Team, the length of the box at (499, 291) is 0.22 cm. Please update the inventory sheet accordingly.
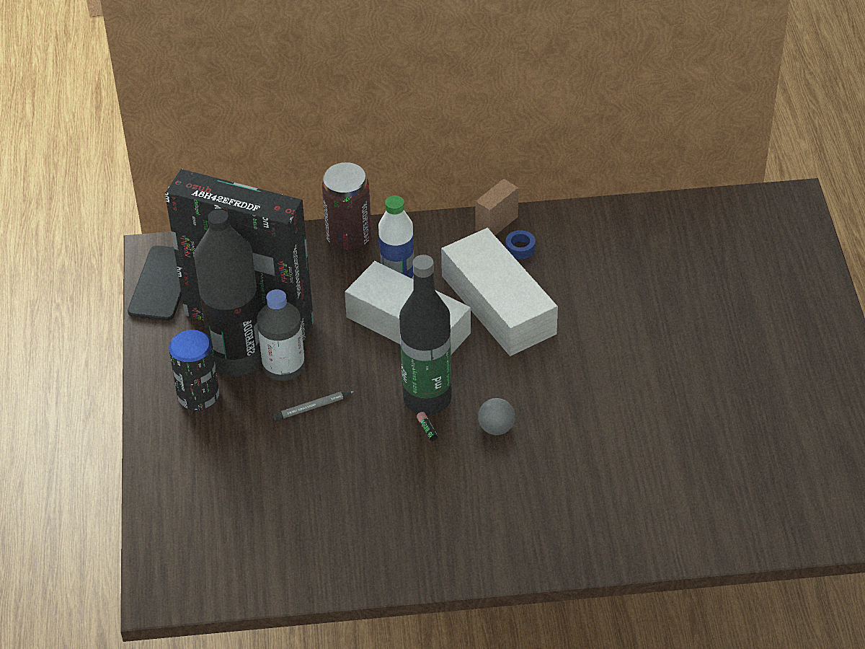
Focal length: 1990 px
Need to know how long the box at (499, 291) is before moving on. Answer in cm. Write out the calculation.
0.22 cm can't be right, so I'll go by the picture.
Distance: about 320.7 cm
Edge pixels: (457, 240), (541, 340)
Size in pixels = sqrt((541 - 457)^2 + (340 - 240)^2) = 131 px
Actual size = distance * size in pixels / focal length = 320.7 * 131 / 1990 = 21.1 cm
